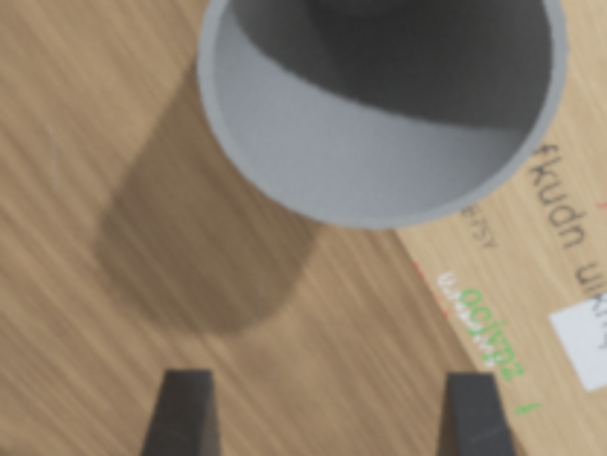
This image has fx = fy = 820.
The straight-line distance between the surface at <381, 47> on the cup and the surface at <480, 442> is 7 inches.
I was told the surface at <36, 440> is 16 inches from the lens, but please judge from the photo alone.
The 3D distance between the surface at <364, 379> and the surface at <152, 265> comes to 4 inches.
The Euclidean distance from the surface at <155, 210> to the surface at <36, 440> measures 6 inches.
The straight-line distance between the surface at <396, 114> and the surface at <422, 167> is 1 inch.
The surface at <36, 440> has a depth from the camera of 15 inches.
